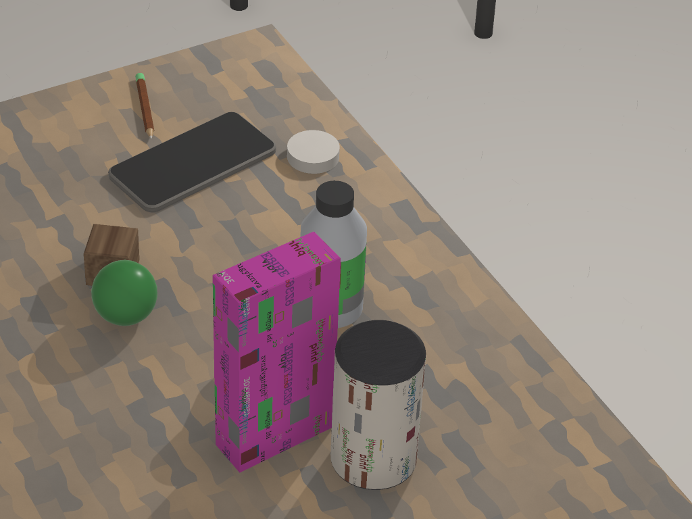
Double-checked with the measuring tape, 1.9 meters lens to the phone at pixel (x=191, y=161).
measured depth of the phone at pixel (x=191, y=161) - 1.9 meters.
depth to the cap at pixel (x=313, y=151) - 1.91 meters.
